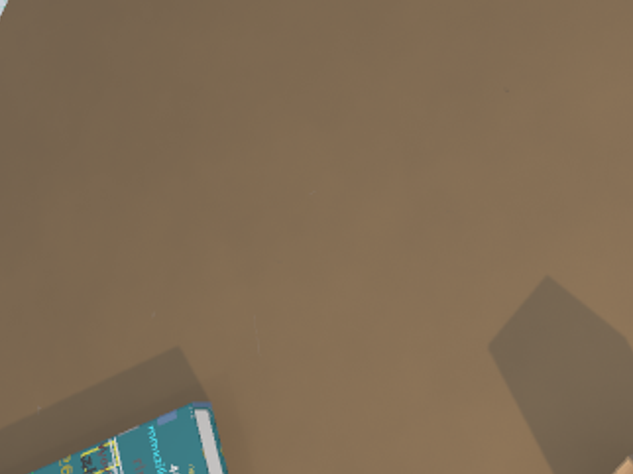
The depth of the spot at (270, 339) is 310 millimetres.
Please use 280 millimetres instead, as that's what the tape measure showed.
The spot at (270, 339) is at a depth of 280 millimetres.
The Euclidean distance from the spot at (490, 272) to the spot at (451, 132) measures 53 millimetres.
